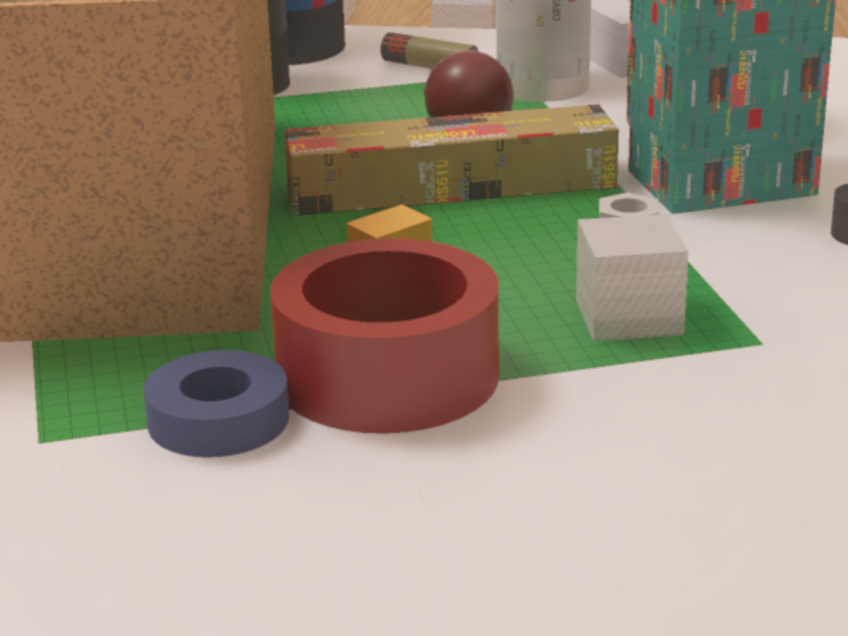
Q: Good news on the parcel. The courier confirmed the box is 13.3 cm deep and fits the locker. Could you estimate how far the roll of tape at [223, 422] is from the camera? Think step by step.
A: Physical size ≈ 6.1 cm
Opposite edges: (146, 410), (286, 397)
Apparent size = √((286 - 146)² + (410 - 397)²) = 141 px
Focal length ≈ 1680 px
Distance from the camera = focal length × physical size / apparent size = 1680 × 6.1 / 141 = 72.7 cm
